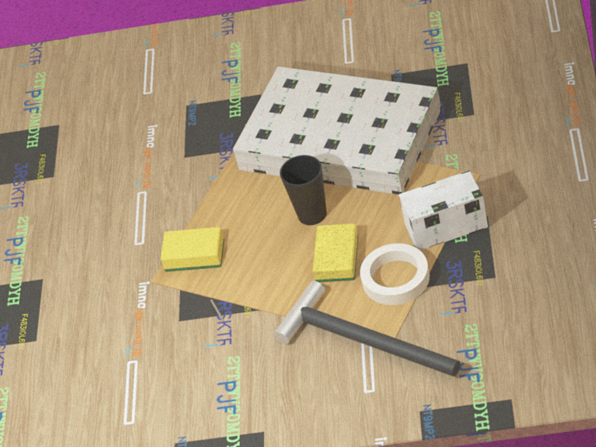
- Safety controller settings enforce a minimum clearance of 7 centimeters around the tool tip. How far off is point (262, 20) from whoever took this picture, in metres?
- 3.21 m
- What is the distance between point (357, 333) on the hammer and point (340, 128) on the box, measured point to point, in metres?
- 0.42 m
